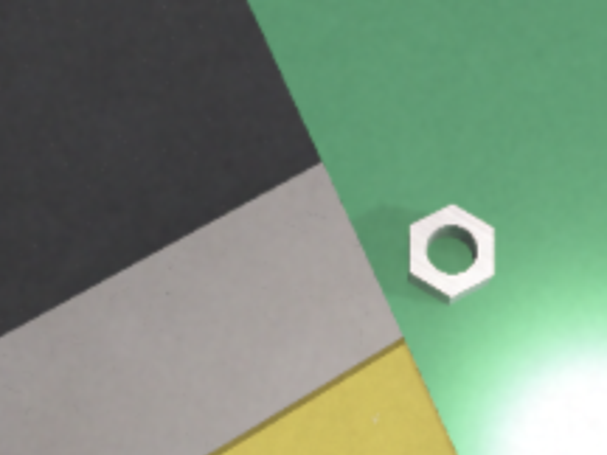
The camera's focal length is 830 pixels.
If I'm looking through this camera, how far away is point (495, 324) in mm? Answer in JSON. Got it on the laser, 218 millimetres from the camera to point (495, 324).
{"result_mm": 218}
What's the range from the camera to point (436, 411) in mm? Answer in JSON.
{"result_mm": 213}
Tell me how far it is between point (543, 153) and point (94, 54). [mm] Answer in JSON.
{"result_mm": 570}
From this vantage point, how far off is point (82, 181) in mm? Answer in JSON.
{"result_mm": 910}
